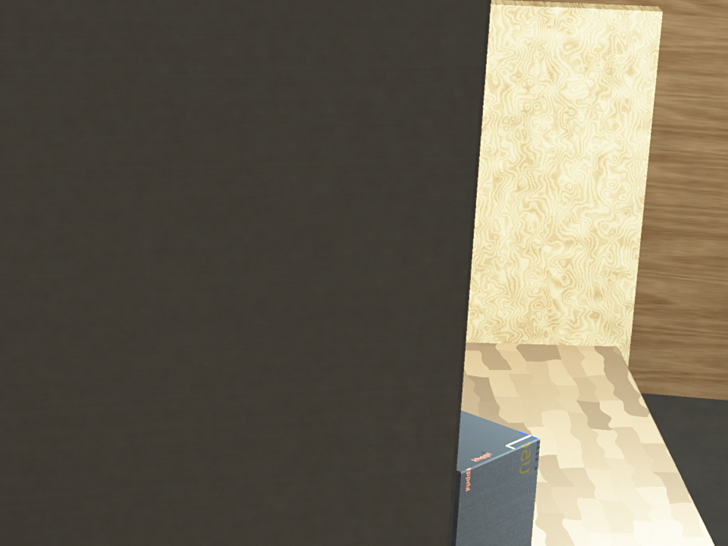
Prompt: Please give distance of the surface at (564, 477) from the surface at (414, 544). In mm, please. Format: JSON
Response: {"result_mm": 697}

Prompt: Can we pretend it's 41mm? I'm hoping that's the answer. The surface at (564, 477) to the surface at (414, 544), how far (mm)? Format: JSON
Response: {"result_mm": 697}

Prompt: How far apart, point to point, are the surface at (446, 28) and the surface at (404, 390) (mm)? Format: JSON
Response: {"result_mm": 177}

